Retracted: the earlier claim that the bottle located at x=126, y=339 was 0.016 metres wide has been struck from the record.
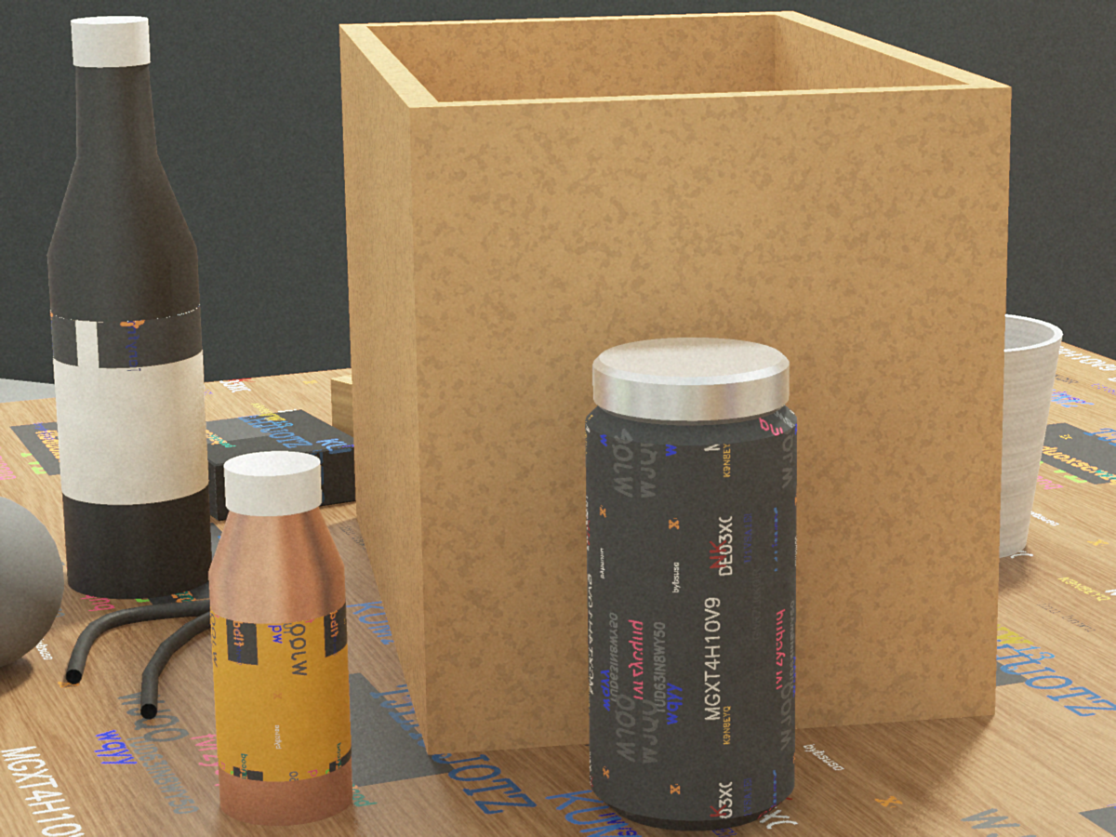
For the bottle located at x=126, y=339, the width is 0.059 metres.
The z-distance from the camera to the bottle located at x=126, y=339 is 1.038 metres.
